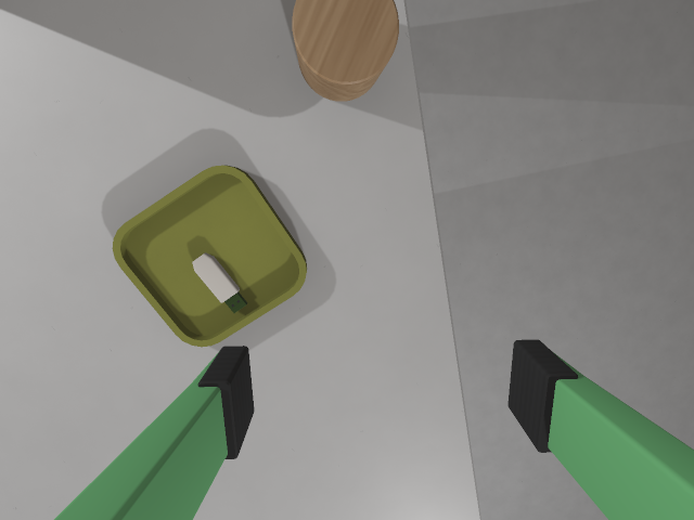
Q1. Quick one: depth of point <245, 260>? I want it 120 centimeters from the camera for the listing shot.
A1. Roughly 28.9 centimeters

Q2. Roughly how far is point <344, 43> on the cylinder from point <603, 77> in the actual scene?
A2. Roughly 128.1 centimeters

